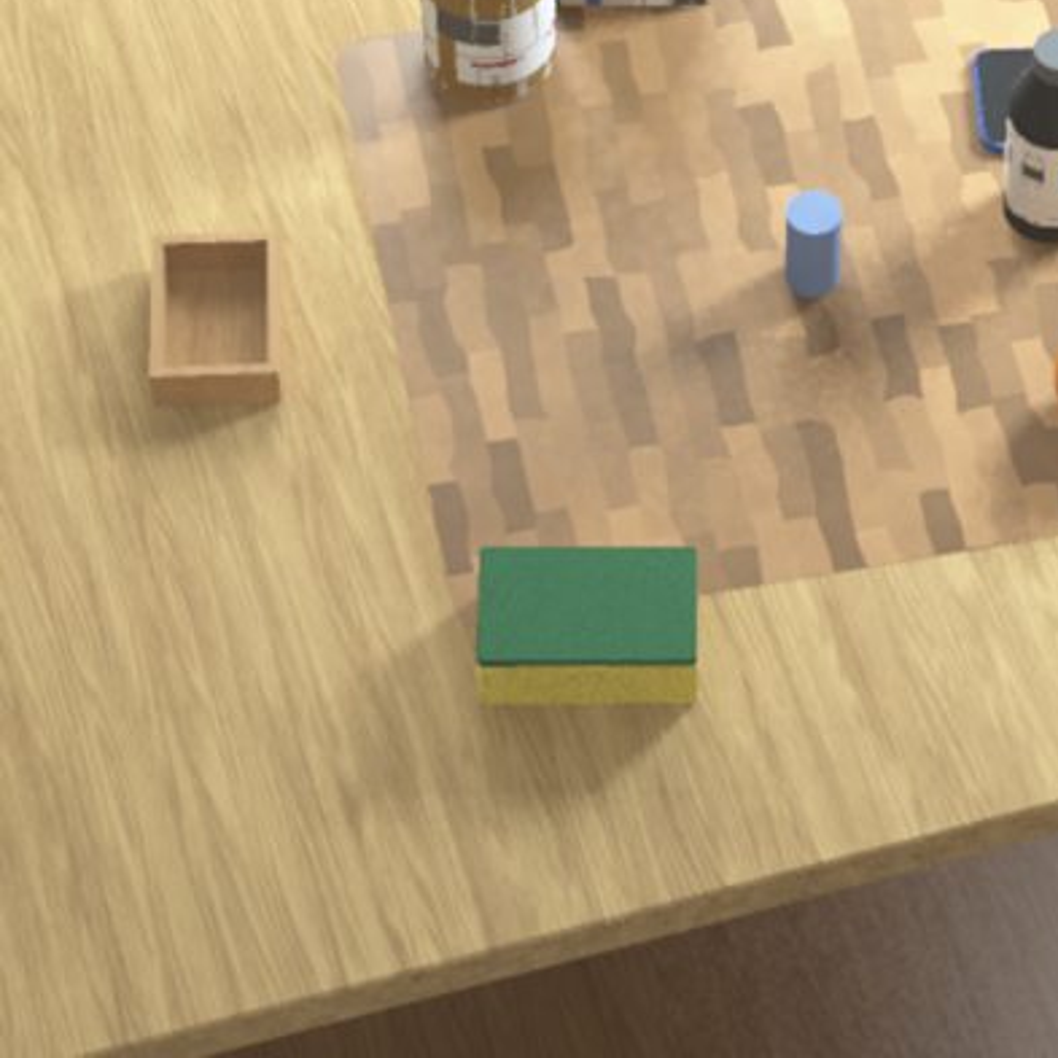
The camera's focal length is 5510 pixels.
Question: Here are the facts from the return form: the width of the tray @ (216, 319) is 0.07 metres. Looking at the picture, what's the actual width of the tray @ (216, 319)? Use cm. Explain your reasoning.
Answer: Physical size ≈ 7.0 cm, as given
No estimate is needed, so the answer is 7.0 cm.
